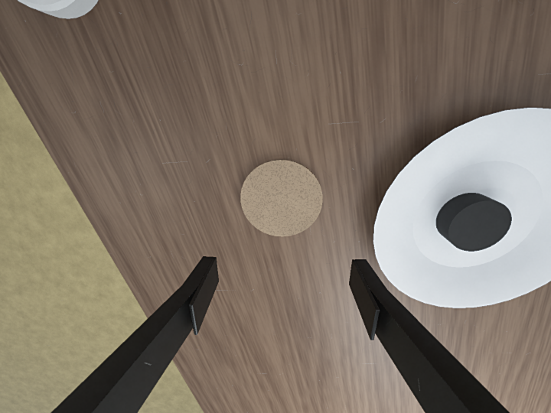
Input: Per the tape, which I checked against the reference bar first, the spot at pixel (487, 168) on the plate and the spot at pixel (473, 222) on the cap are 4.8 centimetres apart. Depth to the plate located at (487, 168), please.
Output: about 20 centimetres
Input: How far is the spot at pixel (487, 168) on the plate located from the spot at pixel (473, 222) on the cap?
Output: 4.8 centimetres
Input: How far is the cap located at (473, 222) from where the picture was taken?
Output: about 19.9 centimetres
